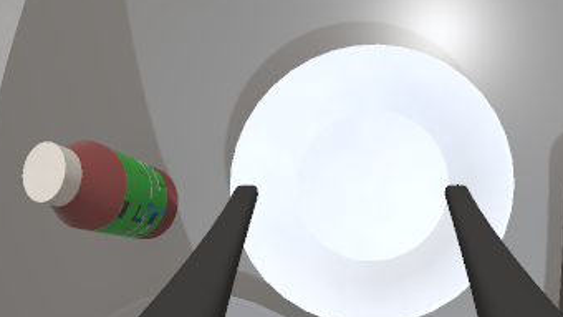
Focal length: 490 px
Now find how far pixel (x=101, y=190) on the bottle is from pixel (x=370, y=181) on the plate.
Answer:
147 mm
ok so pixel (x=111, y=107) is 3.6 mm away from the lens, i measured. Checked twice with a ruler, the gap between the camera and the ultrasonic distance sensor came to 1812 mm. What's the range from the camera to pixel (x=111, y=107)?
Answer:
I think there's been a mix-up: it looks like 342 mm, not 3.6 mm.
